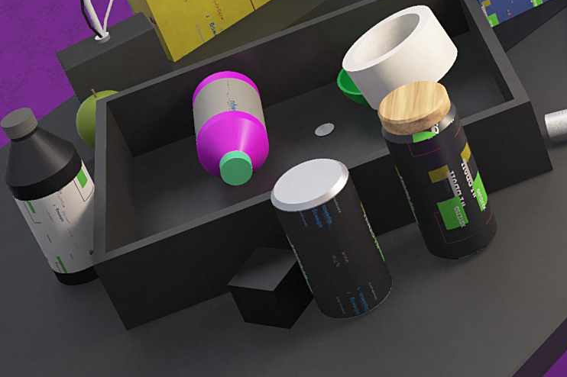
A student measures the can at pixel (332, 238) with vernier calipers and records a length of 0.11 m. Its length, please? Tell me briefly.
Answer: According to the information above, 0.11 m.
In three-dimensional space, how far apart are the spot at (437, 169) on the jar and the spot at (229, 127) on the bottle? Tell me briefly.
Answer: Straight line: 0.24 m.
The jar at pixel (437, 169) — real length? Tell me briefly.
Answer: 0.13 m end to end.
